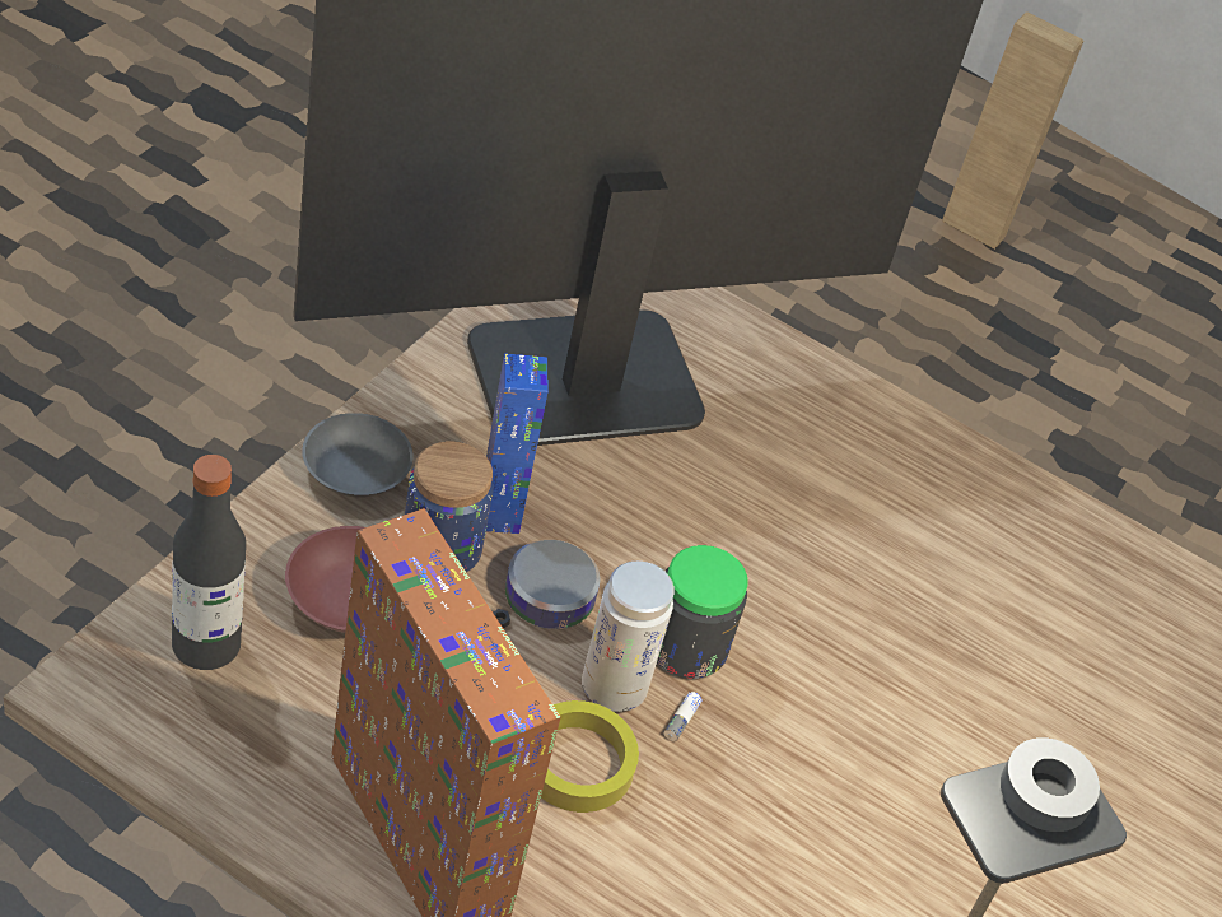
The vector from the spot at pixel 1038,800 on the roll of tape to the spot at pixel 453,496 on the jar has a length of 2 ft.
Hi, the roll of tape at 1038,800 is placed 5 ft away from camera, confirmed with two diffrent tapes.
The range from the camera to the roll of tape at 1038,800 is 5 ft.
